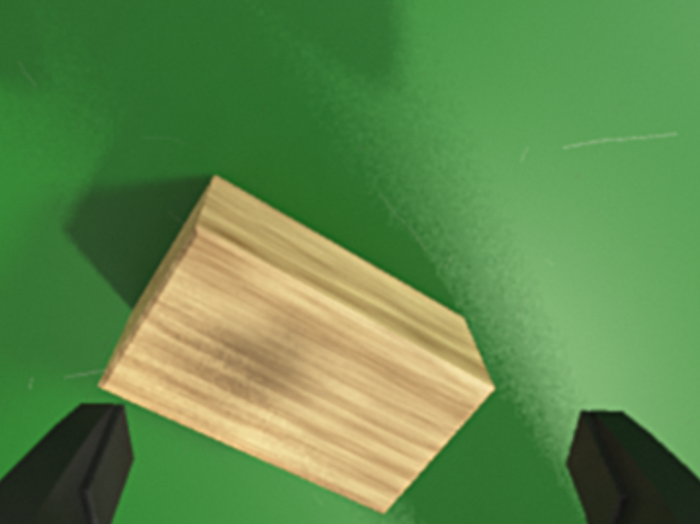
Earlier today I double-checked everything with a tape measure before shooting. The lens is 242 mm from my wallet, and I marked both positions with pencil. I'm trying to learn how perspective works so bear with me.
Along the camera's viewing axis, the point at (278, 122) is 162 mm out.
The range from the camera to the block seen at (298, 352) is 150 mm.
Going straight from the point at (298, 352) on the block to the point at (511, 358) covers 78 mm.
